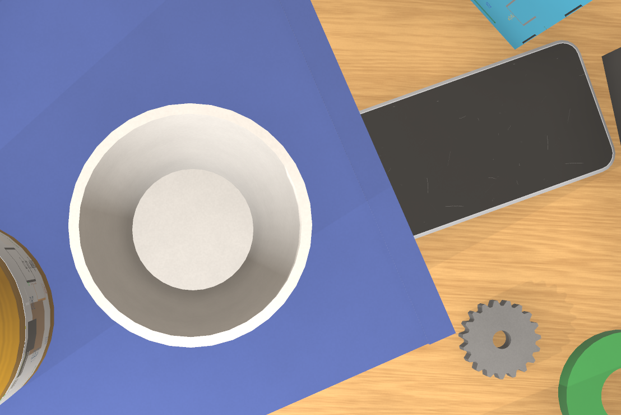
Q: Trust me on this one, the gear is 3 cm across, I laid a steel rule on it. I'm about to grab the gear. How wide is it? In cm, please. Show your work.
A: Actual span ≈ 3.0 cm (your figure)
There's nothing to calculate: the width is 3.0 cm.
